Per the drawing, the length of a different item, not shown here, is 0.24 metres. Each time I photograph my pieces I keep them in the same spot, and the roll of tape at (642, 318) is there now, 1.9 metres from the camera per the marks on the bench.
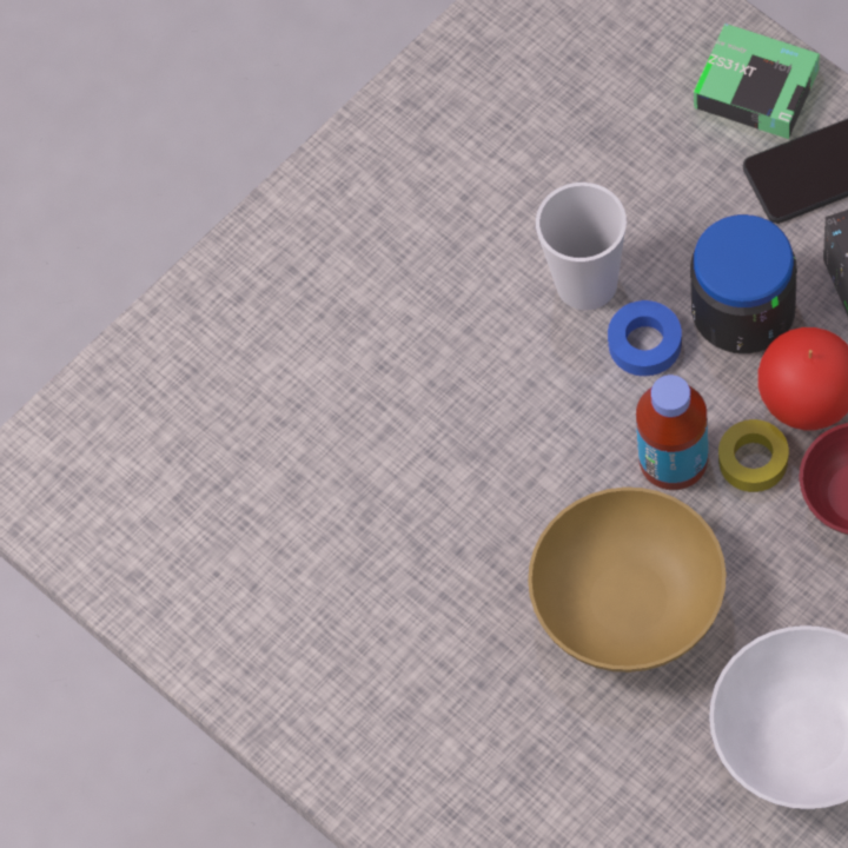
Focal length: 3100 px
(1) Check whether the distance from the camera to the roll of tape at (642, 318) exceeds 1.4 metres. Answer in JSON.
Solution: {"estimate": true}
